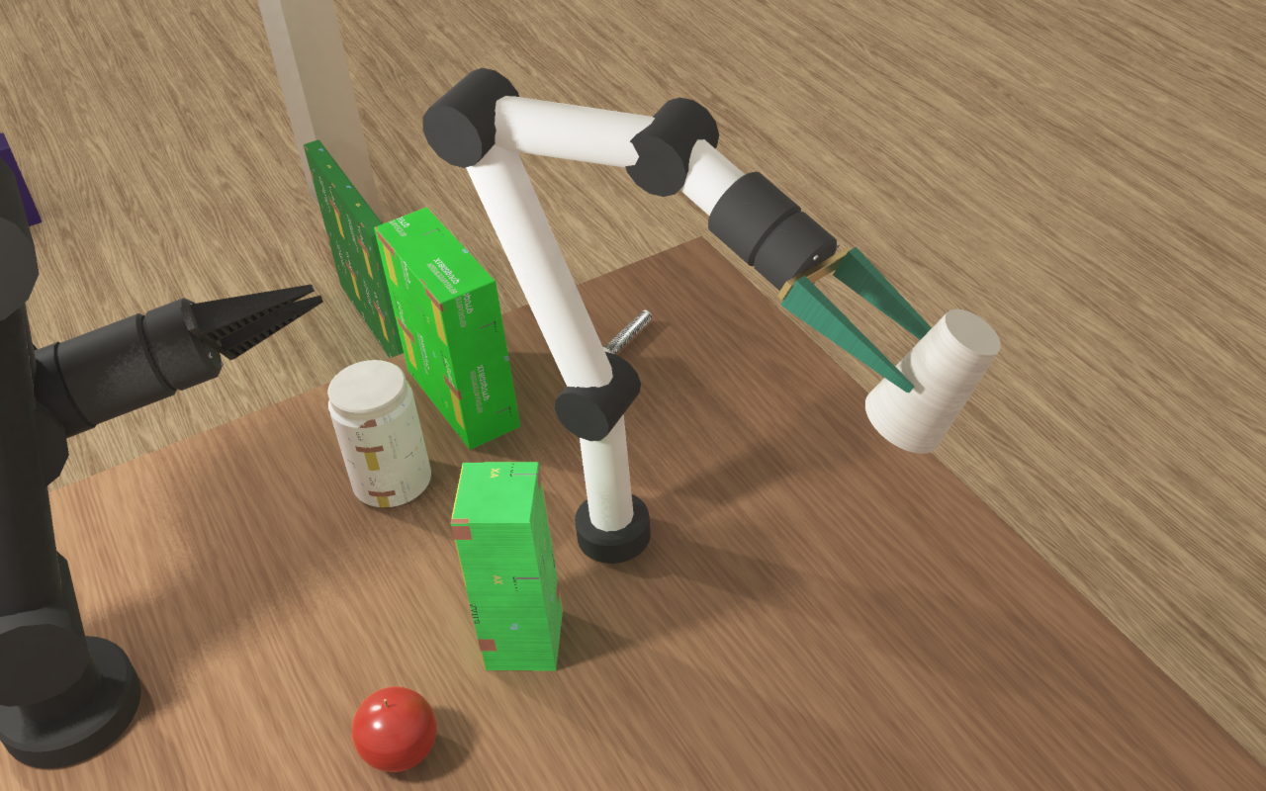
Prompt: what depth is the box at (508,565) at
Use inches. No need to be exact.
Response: 47

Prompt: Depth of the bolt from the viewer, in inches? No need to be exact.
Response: 64

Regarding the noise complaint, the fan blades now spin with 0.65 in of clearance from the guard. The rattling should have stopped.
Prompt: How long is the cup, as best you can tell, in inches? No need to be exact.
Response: 5

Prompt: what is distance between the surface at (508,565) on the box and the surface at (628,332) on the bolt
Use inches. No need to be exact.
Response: 20

